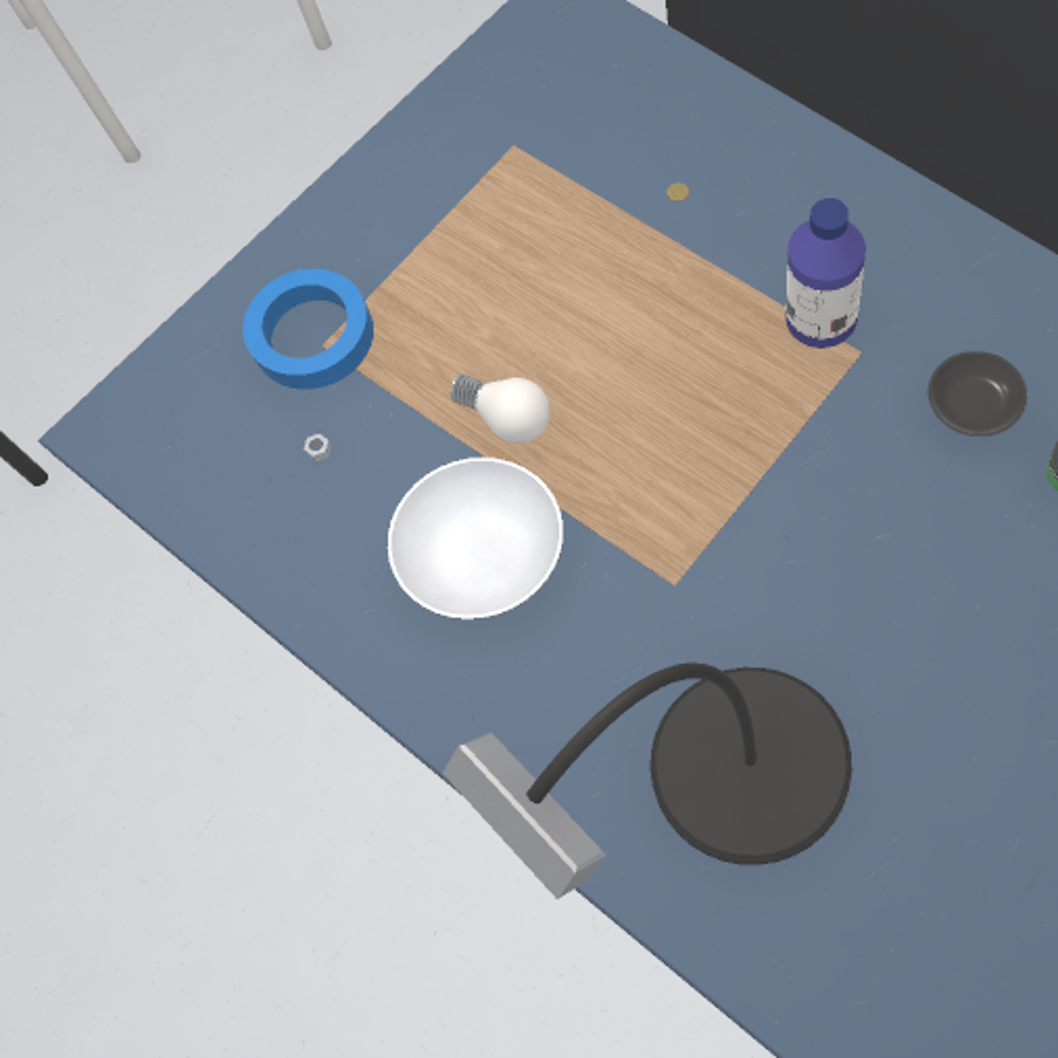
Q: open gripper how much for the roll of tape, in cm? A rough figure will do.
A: 11 centimeters
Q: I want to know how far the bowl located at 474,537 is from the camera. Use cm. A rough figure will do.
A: 109 centimeters
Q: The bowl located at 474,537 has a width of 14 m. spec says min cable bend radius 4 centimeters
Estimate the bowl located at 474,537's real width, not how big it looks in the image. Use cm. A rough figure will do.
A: About 14 centimeters, going by the photo. Is 14 m a typo?
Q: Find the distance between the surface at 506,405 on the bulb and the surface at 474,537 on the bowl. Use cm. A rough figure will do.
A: 11 centimeters
